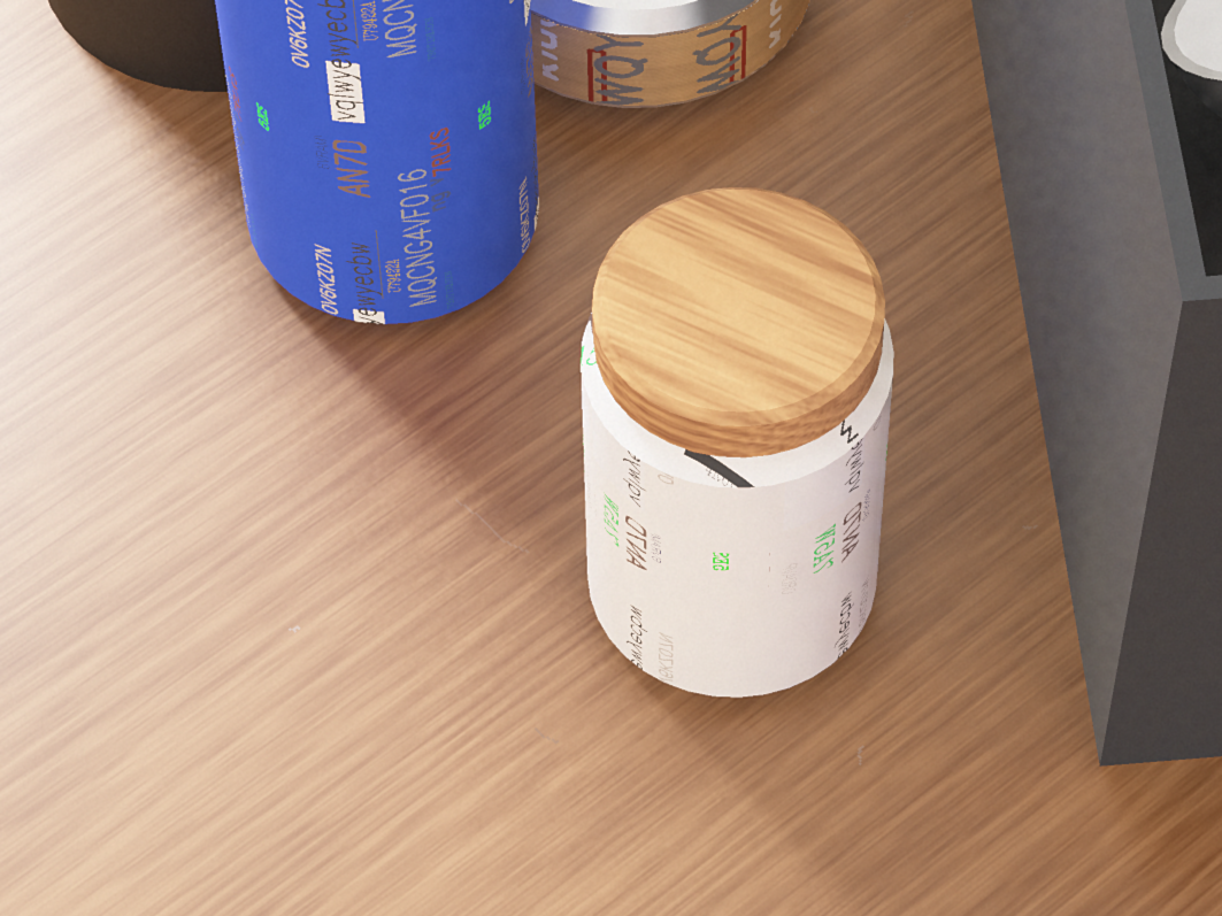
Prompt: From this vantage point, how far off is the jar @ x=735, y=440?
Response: 81.2 cm

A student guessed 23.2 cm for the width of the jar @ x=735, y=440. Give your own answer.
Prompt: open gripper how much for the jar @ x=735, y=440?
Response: 6.1 cm

